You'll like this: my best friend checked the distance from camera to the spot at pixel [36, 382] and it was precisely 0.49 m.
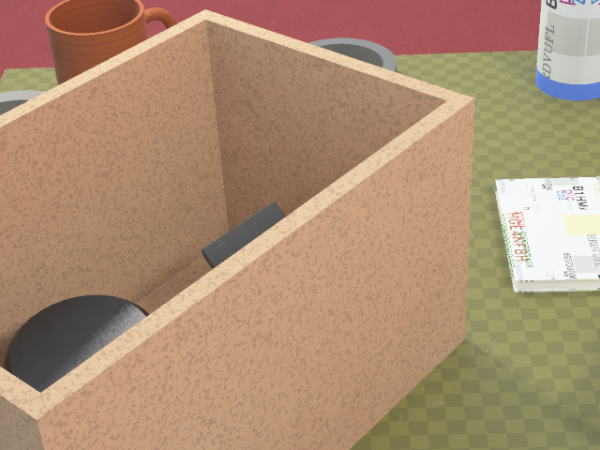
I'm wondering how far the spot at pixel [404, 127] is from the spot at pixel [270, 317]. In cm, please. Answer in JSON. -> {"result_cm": 13.4}
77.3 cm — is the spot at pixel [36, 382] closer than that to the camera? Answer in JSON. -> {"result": true}
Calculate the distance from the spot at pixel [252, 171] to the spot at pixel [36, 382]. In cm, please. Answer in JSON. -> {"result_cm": 18}
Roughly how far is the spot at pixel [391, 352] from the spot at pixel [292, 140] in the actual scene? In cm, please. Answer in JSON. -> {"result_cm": 12.5}
